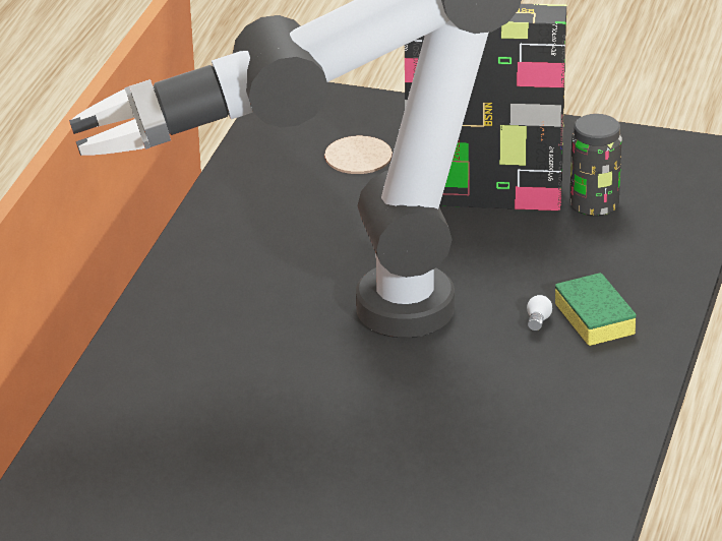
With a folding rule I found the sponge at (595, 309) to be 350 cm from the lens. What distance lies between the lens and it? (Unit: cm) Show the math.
Distance from the camera = 350.0 cm, as given
No estimate is needed, so the answer is 350.0 cm.
